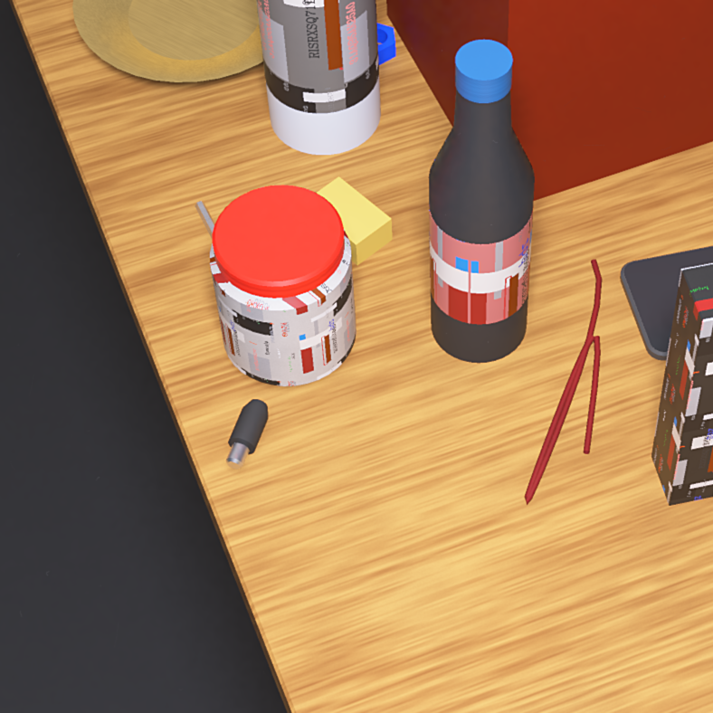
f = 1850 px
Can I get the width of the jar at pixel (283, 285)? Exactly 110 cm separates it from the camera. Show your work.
Distance from the camera = 110.0 cm (from the question)
Edges: (215, 290), (352, 280)
Size in the image = sqrt((352 - 215)^2 + (290 - 280)^2) = 137 px
Actual size = distance from the camera * size in the image / focal length = 110.0 * 137 / 1850 = 8.1 cm
